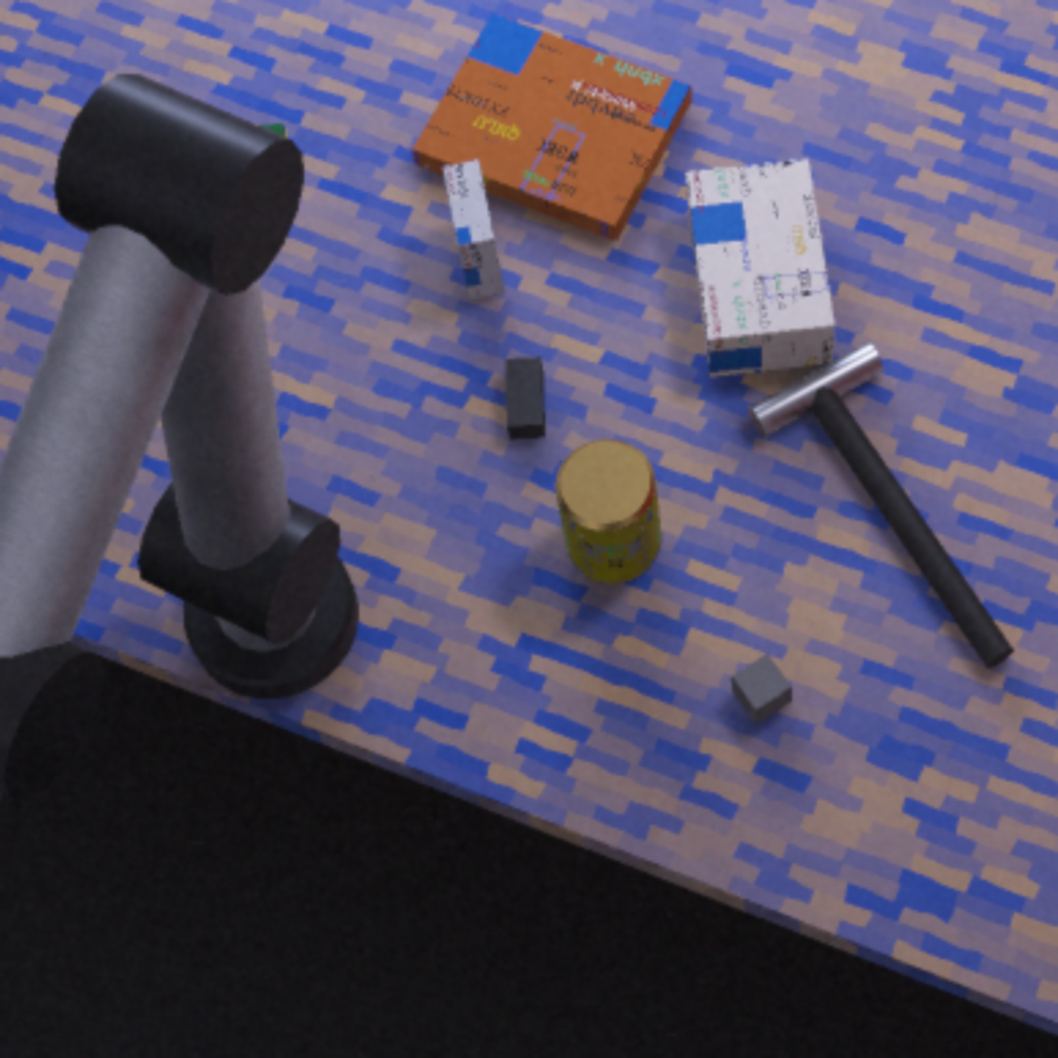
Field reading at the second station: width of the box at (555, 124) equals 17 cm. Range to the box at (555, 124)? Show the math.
True size ≈ 17.0 cm (given)
Edge pixels: (451, 86), (656, 164)
Size in the image = sqrt((656 - 451)^2 + (164 - 86)^2) = 219 px
Focal length ≈ 2390 px
Depth = focal length * true size / size in the image = 2390 * 17.0 / 219 = 185.5 cm
